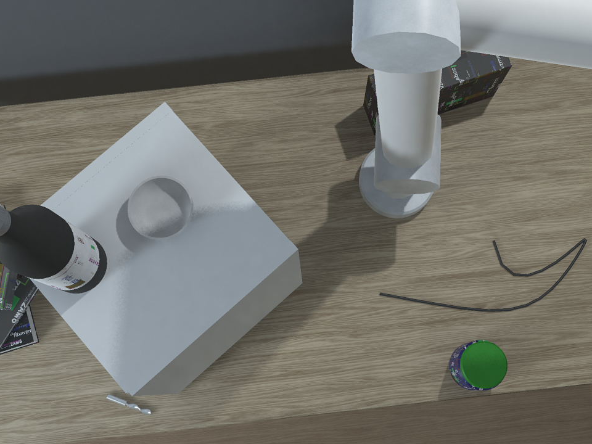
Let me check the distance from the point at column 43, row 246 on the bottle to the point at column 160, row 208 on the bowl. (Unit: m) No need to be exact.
0.24 m.

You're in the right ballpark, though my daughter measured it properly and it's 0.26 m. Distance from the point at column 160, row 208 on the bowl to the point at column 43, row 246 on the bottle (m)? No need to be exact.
0.26 m.

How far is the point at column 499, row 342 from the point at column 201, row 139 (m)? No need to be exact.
0.68 m.

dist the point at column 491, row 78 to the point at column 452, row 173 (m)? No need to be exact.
0.2 m.

